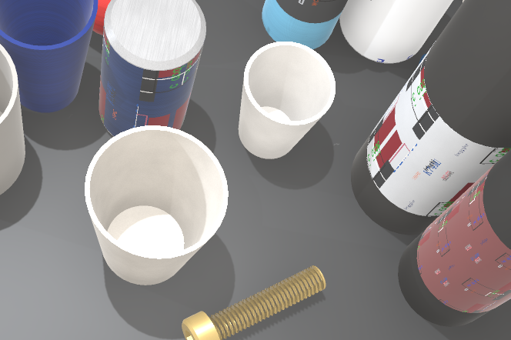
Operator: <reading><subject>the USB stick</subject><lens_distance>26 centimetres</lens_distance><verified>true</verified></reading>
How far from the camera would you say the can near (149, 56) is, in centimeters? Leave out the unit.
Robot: 57.1
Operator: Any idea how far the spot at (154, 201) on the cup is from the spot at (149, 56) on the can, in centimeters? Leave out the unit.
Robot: 12.3
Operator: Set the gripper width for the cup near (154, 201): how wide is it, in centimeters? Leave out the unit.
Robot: 9.4
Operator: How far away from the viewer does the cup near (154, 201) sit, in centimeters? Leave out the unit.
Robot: 66.1
